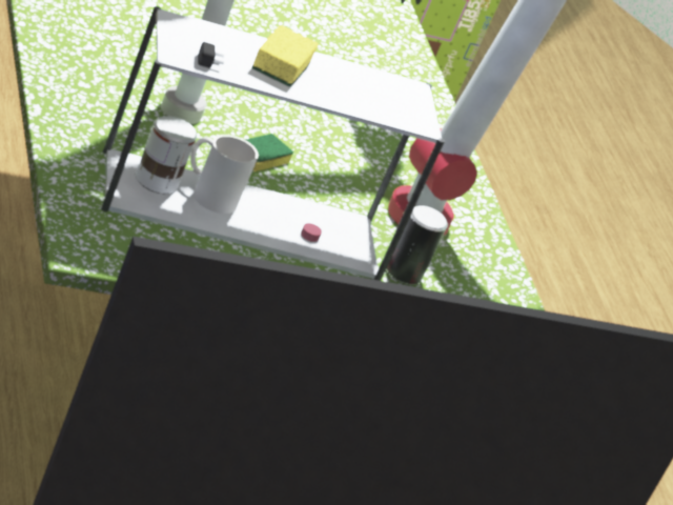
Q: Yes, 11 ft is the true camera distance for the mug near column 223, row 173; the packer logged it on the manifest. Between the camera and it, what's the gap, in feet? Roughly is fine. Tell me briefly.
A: 11 ft.
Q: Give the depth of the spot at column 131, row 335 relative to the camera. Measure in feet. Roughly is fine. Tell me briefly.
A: The camera is 9 ft from the spot at column 131, row 335.
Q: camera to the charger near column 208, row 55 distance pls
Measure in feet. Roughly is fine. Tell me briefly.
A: 10 ft.
